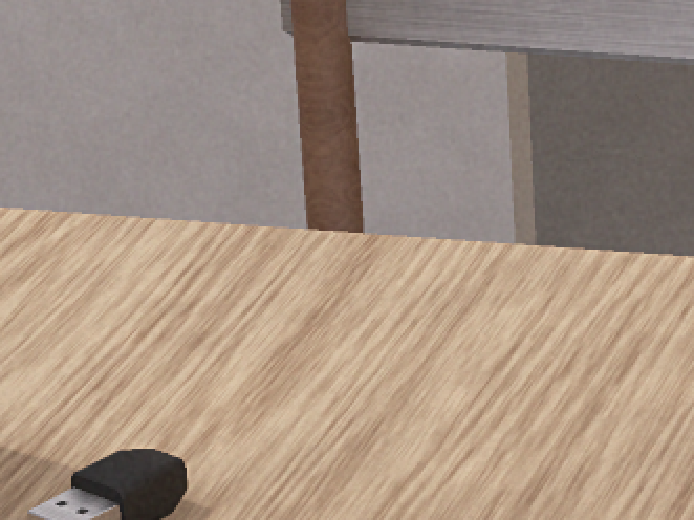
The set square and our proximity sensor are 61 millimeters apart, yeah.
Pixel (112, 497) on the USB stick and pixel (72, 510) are 8 millimeters apart.
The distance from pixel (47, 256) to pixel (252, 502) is 133 millimeters.
